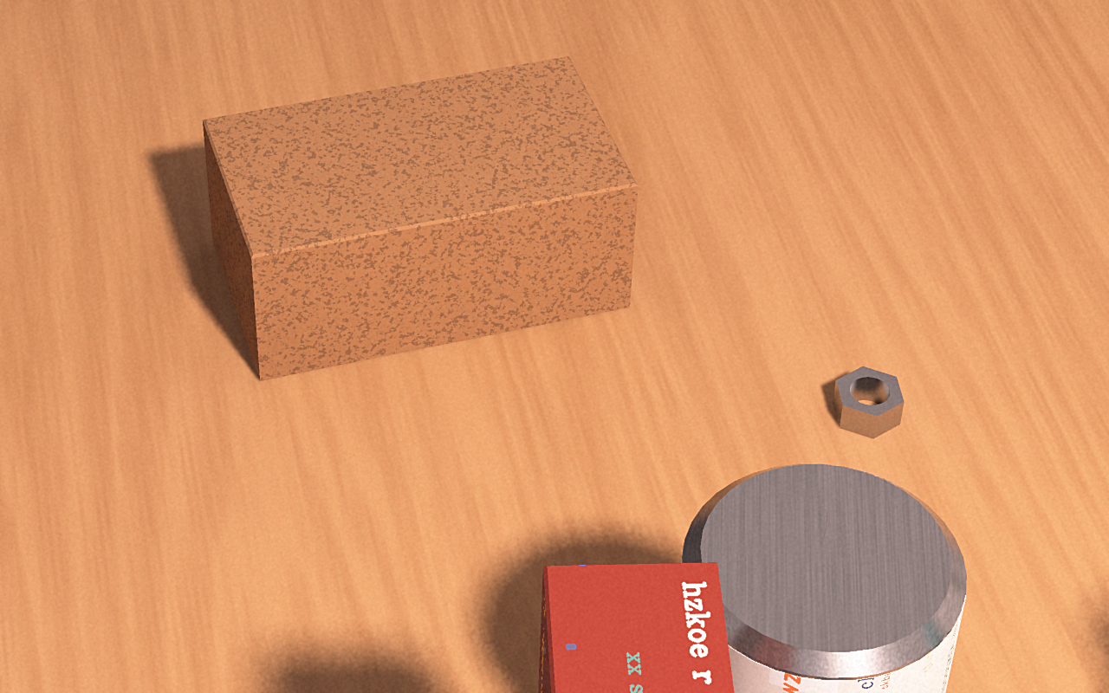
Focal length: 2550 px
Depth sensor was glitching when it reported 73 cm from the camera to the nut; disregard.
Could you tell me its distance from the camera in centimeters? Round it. 80 cm
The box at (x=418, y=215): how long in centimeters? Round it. 14 cm
